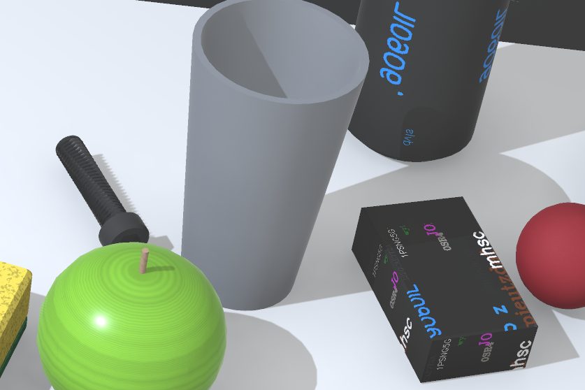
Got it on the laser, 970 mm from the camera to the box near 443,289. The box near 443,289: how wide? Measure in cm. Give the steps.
Distance = 97.0 cm (given)
Opposite edges: (386, 317), (498, 259)
Span in pixels = sqrt((498 - 386)^2 + (317 - 259)^2) = 126 px
Focal length: about 2250 px
True span = distance * span in pixels / focal length = 97.0 * 126 / 2250 = 5.4 cm
